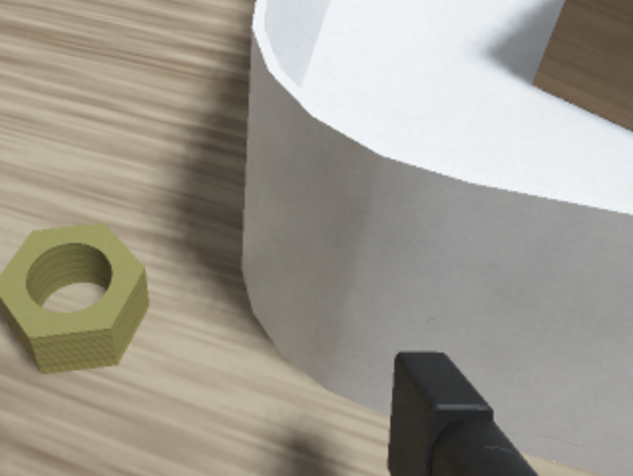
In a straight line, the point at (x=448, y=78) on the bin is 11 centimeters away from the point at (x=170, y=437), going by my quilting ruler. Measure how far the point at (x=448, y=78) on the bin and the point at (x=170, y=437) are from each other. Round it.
11 centimeters.

